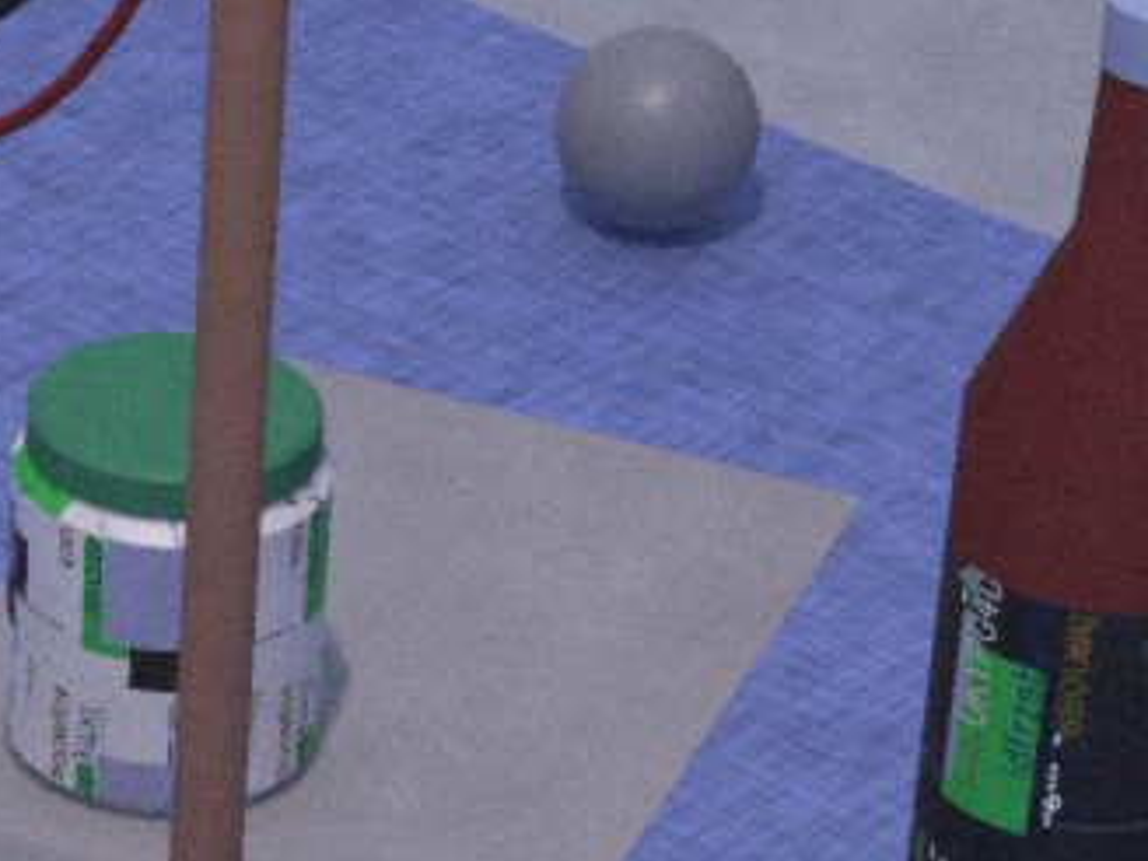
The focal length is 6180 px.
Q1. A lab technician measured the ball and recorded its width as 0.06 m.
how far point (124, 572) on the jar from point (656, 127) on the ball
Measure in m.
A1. 0.35

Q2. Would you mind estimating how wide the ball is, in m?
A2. 0.06

